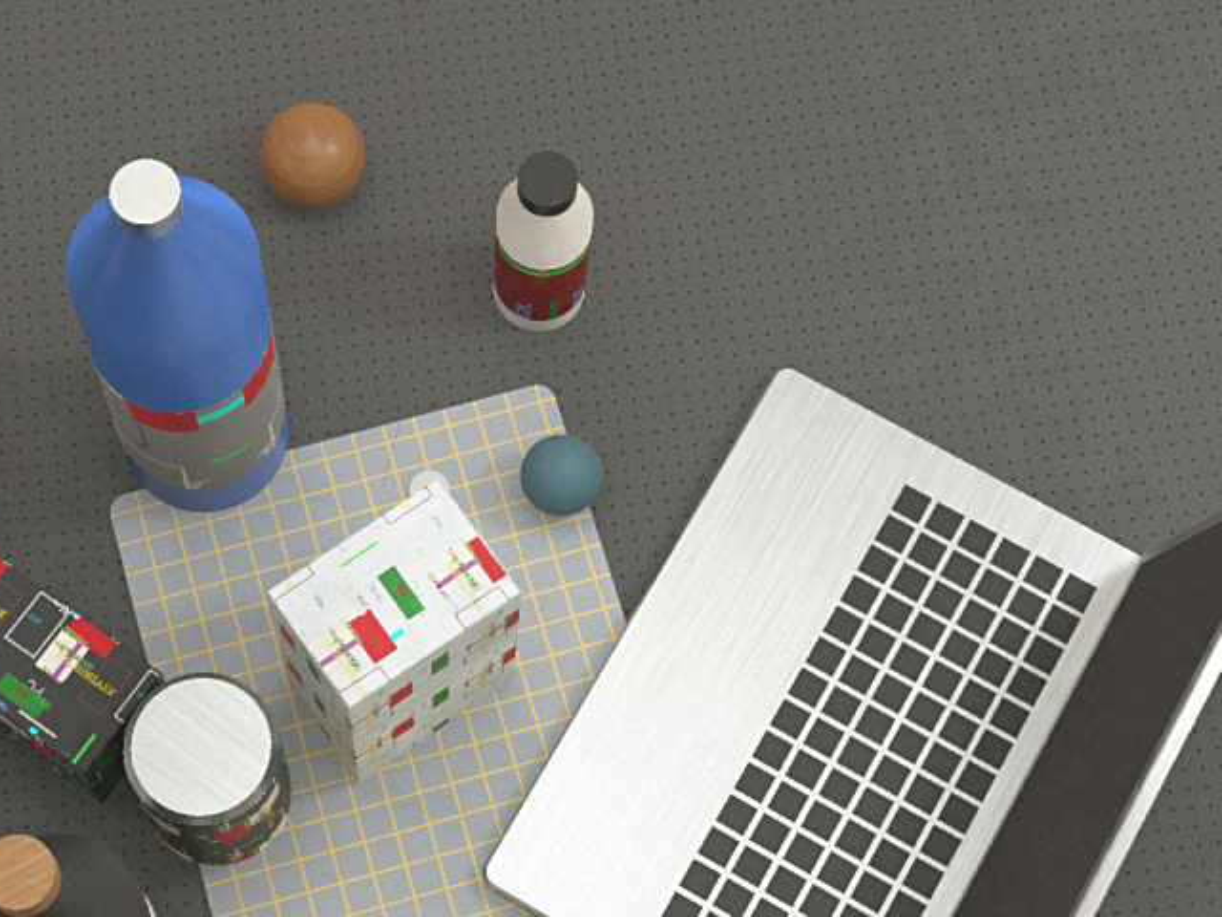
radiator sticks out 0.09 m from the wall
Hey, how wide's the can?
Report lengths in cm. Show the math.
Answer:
Depth ≈ 129.9 cm
Endpoints: (141, 803), (277, 734)
Size in the image = √((277 − 141)² + (803 − 734)²) = 153 px
Focal length ≈ 2770 px
Actual size = depth × size in the image ÷ focal length = 129.9 × 153 ÷ 2770 = 7.2 cm
